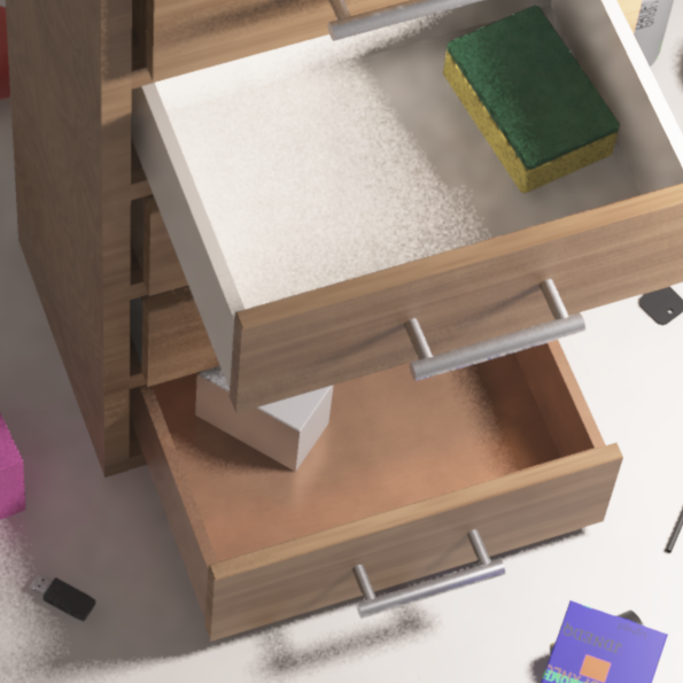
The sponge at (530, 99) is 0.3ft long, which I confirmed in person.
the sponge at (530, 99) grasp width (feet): 0.2
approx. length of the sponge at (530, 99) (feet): 0.3
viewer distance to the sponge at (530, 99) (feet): 5.5
